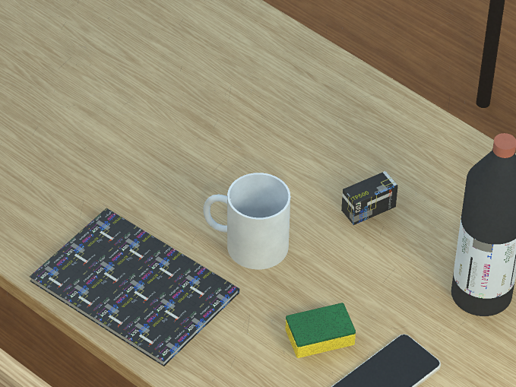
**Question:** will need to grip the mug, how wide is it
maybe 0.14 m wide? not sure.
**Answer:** Roughly 0.11 m.

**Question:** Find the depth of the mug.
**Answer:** Roughly 2.82 m.

